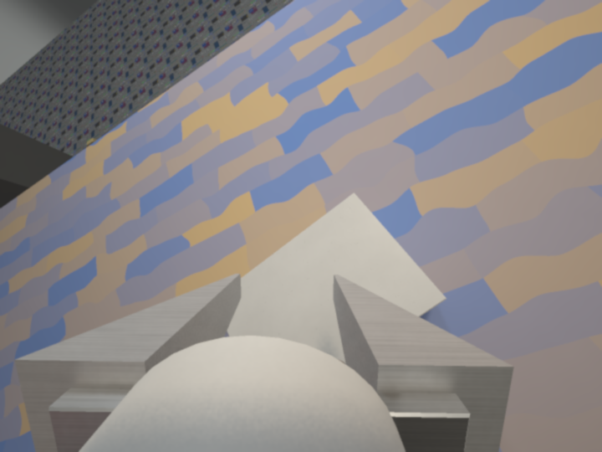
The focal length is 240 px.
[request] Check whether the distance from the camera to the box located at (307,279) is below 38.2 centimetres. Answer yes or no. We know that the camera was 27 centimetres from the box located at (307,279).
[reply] Yes
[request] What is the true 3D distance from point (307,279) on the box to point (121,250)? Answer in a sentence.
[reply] The vector from point (307,279) on the box to point (121,250) has a length of 42.4 centimetres.
